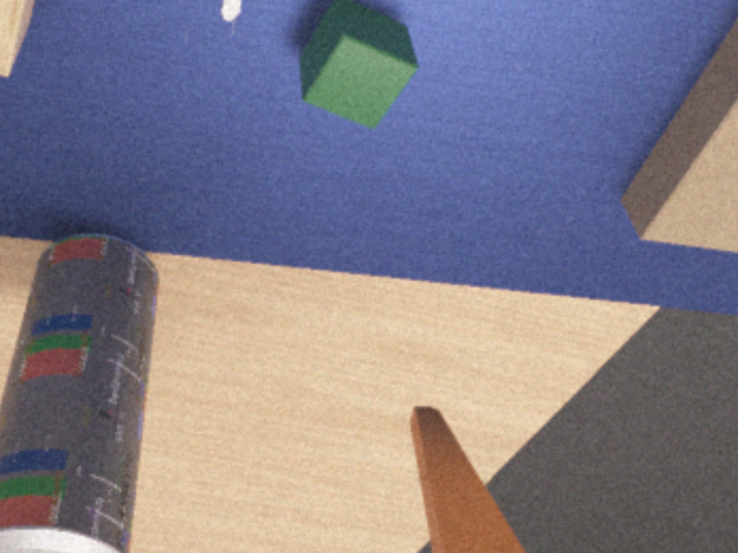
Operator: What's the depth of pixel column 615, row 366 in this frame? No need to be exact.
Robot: Somewhere near 184 centimetres.
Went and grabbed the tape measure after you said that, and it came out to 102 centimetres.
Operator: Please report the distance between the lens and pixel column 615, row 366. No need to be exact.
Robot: From what you told me, 102 centimetres.
